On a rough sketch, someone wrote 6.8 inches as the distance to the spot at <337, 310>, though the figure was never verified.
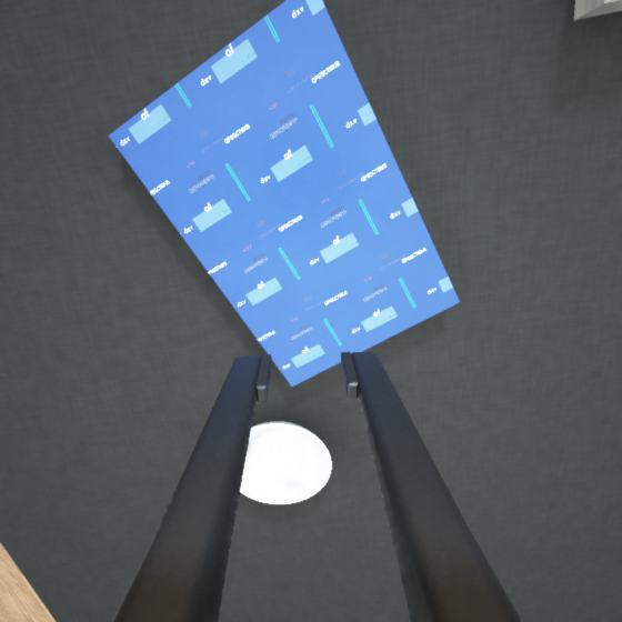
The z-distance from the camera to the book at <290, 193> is 9.8 inches.
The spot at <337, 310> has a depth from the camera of 11.2 inches.
